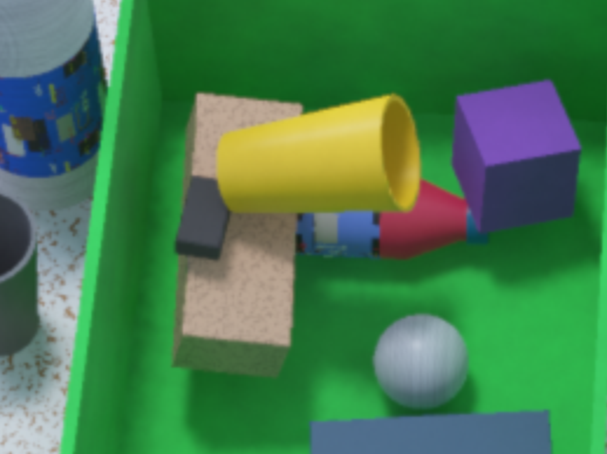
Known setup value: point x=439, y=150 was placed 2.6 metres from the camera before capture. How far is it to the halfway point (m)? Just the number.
1.3
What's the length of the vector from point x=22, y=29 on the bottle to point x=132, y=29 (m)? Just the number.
0.09
